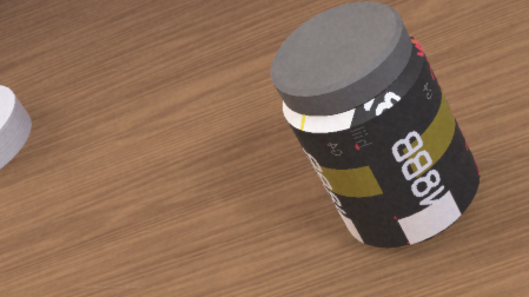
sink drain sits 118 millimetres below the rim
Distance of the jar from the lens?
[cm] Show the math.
Real size: about 10.9 cm
Opposite edges: (319, 14), (431, 237)
Apparent size = sqrt((431 - 319)^2 + (237 - 14)^2) = 250 px
Focal length: about 1490 px
Distance from the camera = focal length * real size / apparent size = 1490 * 10.9 / 250 = 65.0 cm
